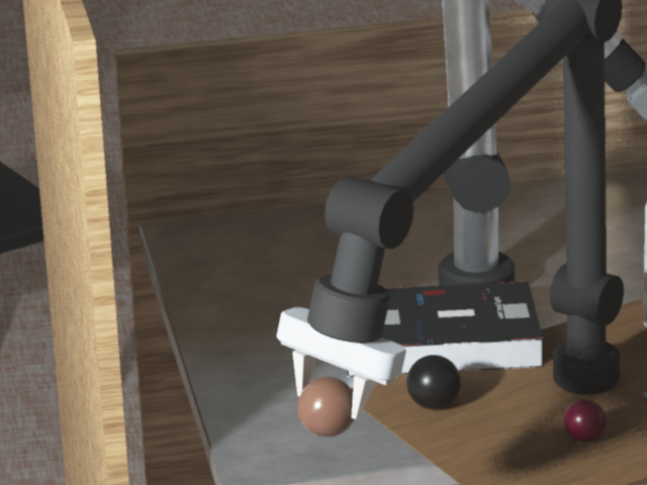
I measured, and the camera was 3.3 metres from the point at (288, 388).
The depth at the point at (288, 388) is 3.3 metres.
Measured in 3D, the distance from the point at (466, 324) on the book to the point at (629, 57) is 0.4 metres.
